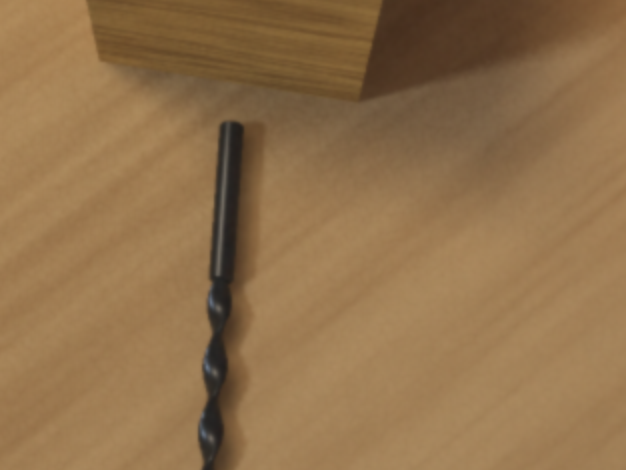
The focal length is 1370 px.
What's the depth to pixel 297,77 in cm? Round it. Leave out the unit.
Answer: 23
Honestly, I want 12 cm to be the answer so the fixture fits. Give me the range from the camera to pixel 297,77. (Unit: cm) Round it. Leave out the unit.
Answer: 23
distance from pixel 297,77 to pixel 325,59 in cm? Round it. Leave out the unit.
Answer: 1
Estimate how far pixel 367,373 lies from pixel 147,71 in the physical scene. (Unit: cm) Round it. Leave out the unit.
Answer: 6
